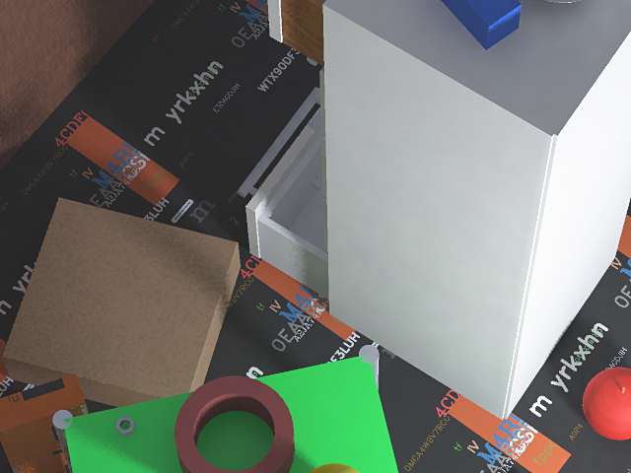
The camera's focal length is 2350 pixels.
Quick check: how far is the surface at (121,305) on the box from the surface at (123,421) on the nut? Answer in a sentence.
The straight-line distance between the surface at (121,305) on the box and the surface at (123,421) on the nut is 0.26 m.
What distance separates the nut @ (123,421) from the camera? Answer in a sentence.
The nut @ (123,421) sits 2.23 m from the camera.
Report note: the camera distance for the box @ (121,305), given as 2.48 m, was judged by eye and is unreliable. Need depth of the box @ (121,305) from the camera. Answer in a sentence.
Seen from the camera, the box @ (121,305) lies at a depth of 2.47 m.
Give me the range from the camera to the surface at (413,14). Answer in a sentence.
The surface at (413,14) is at a depth of 1.92 m.
